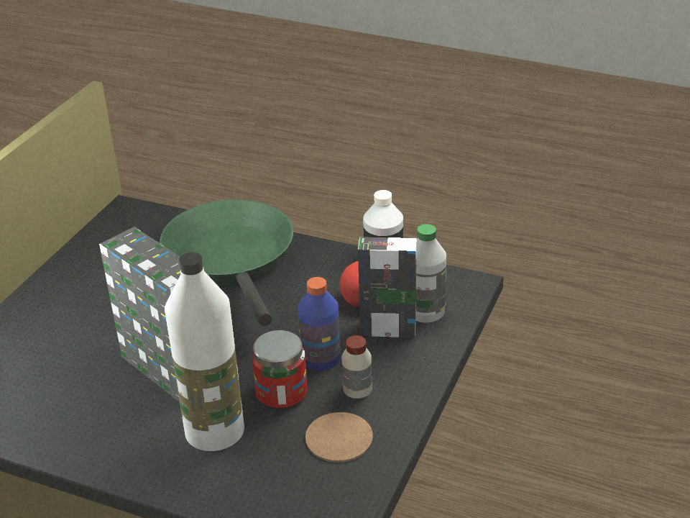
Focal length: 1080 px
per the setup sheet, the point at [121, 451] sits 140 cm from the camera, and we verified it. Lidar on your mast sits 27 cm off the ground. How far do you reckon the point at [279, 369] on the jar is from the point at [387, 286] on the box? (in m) 0.21 m.
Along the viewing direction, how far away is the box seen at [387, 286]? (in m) 1.52 m.
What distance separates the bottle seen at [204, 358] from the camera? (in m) 1.31 m.
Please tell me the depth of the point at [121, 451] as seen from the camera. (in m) 1.4 m.
